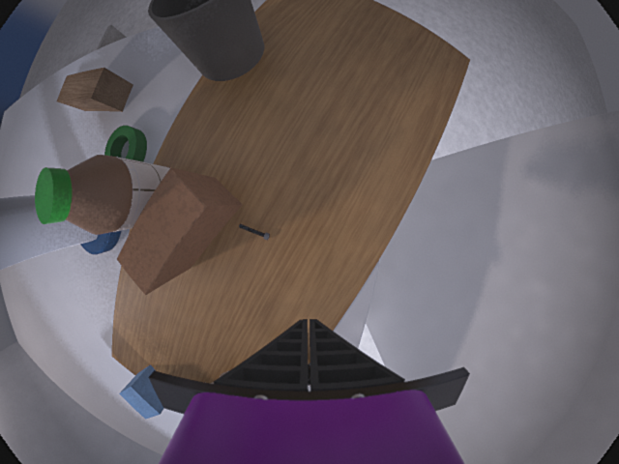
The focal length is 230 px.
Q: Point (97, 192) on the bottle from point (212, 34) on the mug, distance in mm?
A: approx 131 millimeters
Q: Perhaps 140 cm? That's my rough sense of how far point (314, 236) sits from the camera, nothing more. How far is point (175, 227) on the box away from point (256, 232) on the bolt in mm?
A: Somewhere around 80 millimeters.
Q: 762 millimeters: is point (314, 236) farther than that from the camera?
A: no
